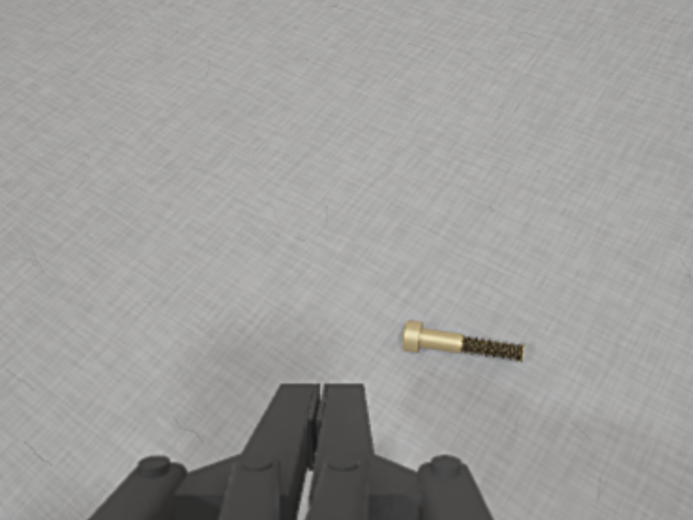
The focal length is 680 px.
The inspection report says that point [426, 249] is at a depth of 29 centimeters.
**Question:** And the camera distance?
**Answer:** 29 centimeters

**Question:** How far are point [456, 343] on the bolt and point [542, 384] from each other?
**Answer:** ~3.5 centimeters

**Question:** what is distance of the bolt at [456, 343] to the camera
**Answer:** ~25.3 centimeters

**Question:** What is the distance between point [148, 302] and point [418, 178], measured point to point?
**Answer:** ~13.1 centimeters

